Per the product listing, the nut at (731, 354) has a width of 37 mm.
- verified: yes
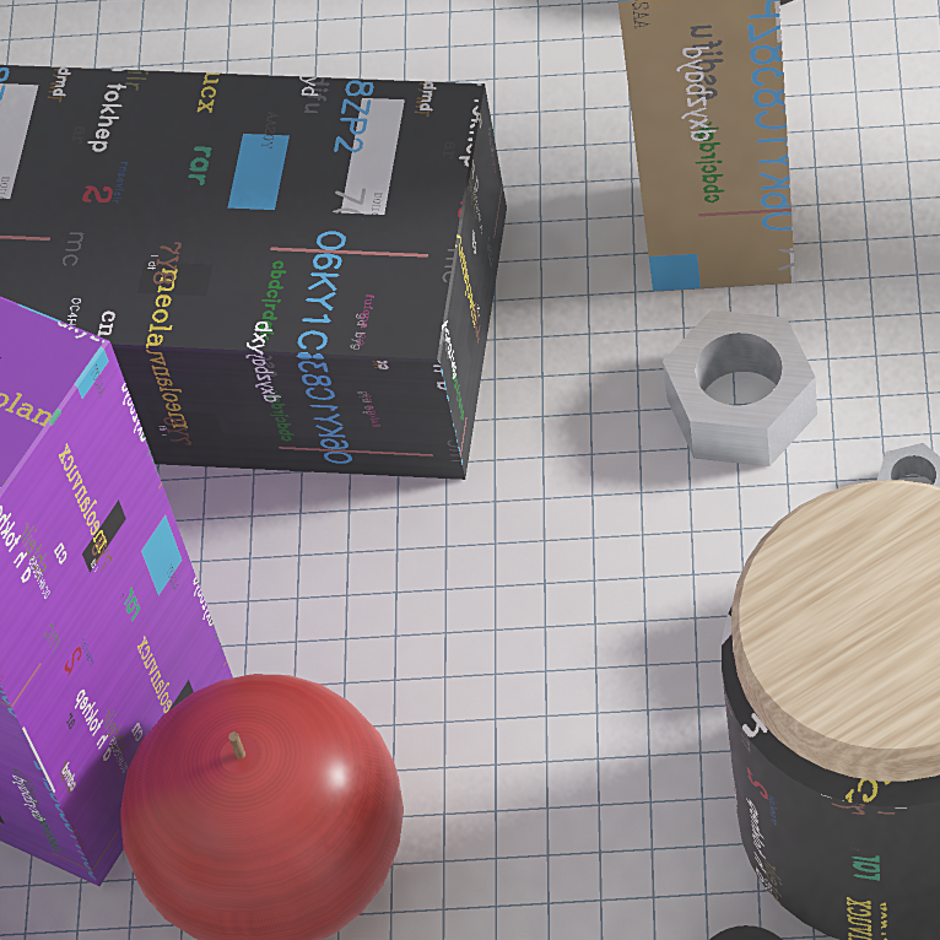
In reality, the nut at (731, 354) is 37 mm wide.
